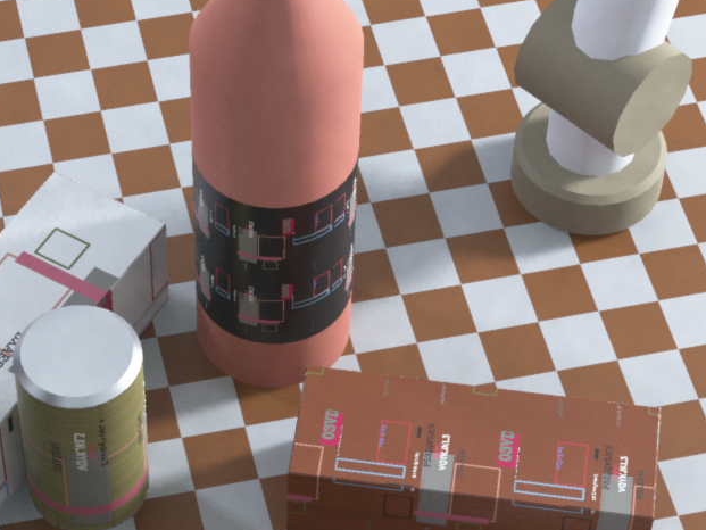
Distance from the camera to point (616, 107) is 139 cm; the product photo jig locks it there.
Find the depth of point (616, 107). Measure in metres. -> 1.39 meters
